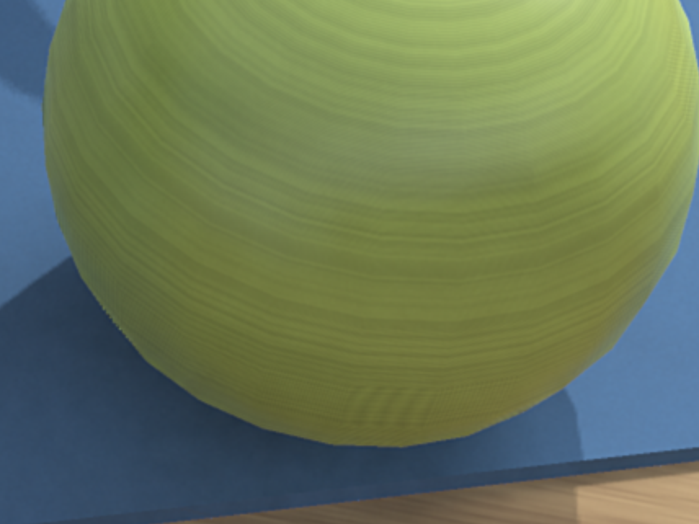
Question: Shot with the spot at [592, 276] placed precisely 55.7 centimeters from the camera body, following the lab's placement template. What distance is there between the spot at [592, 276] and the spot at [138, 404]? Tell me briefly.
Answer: 6.9 centimeters

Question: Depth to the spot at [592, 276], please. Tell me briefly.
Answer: From what you told me, 55.7 centimeters.

